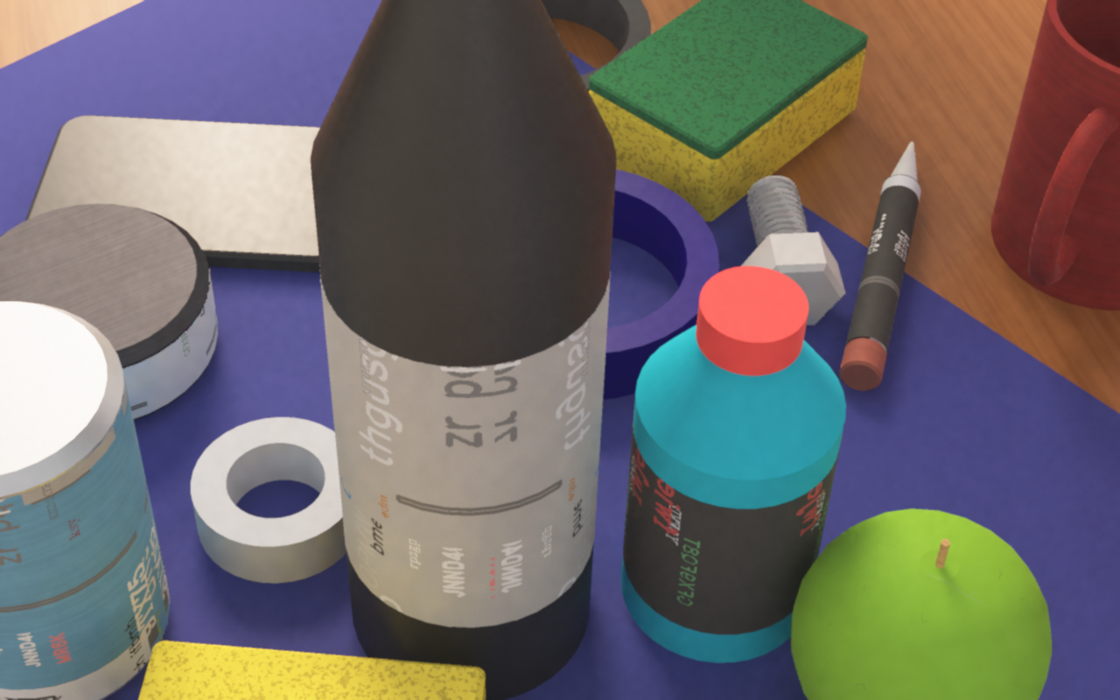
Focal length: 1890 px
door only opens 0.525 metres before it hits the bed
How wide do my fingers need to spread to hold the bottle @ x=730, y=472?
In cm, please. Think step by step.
Distance ≈ 54.7 cm
Edges: (630, 454), (833, 473)
Size in the image = √((833 - 630)² + (473 - 454)²) = 204 px
Physical size = distance × size in the image / focal length = 54.7 × 204 / 1890 = 5.9 cm
